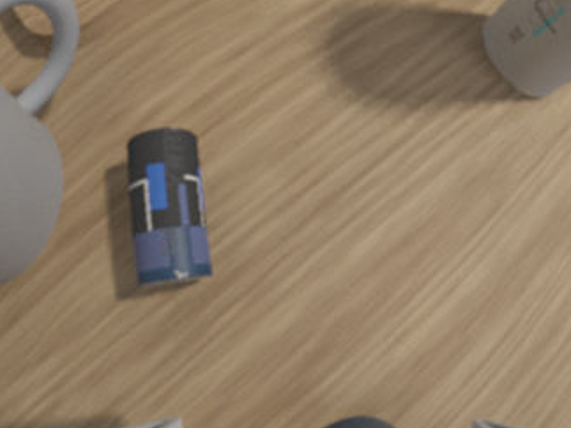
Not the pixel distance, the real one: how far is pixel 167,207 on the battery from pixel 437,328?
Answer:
113mm.
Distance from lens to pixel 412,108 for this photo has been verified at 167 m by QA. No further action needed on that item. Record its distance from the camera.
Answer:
About 167mm, going by the photo. Is 167 m a typo?
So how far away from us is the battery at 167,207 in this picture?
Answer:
123mm.
